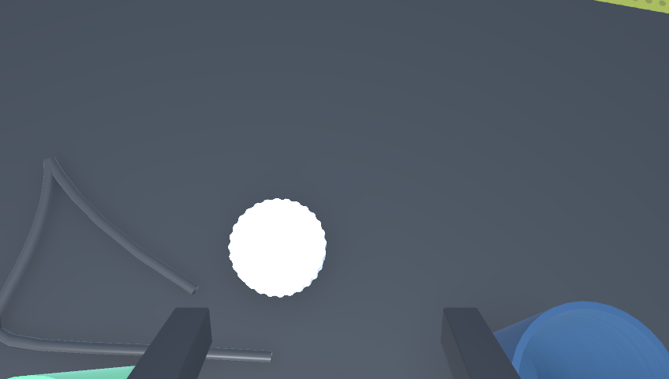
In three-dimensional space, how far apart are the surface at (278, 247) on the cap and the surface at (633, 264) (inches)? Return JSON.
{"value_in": 8.8}

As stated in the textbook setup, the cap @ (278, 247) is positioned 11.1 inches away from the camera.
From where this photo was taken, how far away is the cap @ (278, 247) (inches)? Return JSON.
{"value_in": 11.1}

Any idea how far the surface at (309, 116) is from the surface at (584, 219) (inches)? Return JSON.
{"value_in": 7.6}

